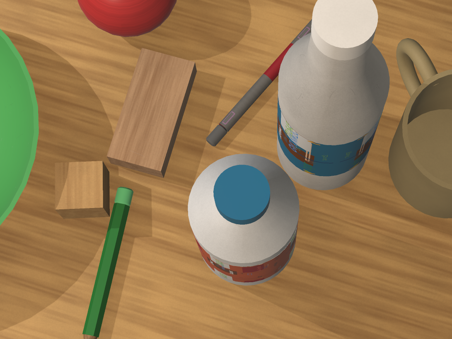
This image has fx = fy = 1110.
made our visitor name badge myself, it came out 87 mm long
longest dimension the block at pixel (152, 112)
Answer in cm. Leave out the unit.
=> 7.8
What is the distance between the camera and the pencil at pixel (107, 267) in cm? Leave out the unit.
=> 70.7
